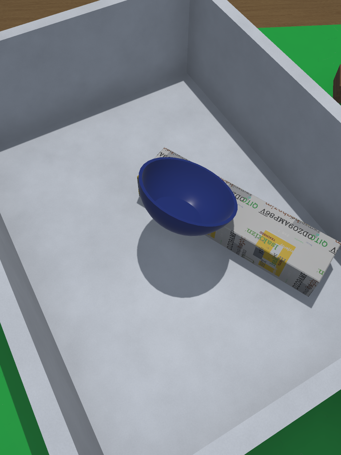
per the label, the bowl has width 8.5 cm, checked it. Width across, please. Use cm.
No need to estimate: it's 8.5 cm.

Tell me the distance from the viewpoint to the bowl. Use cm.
It's 39.7 cm away.

